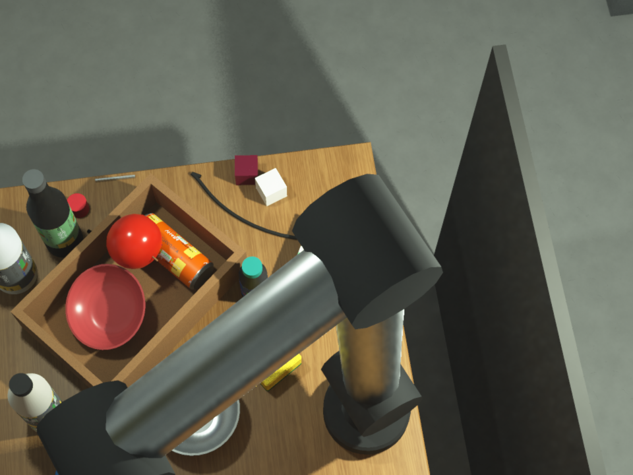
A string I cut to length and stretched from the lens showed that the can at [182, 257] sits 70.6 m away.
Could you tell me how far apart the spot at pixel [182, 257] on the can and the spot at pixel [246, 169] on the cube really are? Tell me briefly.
Roughly 7.3 inches in a straight line.

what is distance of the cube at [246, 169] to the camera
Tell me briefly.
Somewhere near 73.7 inches.

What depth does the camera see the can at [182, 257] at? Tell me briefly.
70.6 m can't be right. It looks like about 70.6 inches.

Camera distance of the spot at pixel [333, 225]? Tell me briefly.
Around 41.5 inches.

